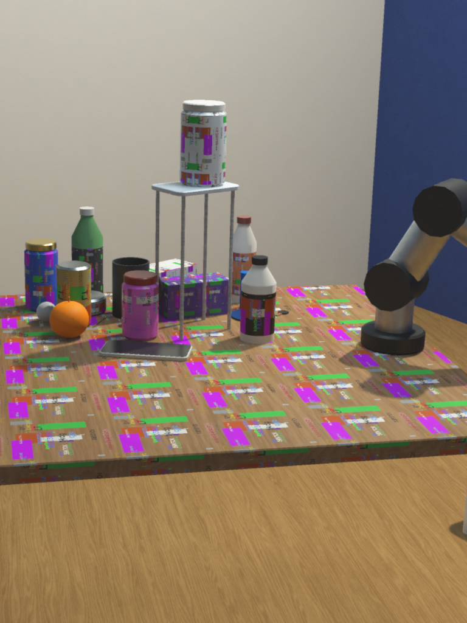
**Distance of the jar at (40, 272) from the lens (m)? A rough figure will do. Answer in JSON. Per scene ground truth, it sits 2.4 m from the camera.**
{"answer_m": 2.4}

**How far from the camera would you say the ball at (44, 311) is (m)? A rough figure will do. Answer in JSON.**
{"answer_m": 2.3}

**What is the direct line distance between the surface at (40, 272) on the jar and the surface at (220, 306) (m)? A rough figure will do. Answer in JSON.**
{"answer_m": 0.4}

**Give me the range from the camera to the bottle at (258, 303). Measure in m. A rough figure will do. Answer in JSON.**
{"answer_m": 2.2}

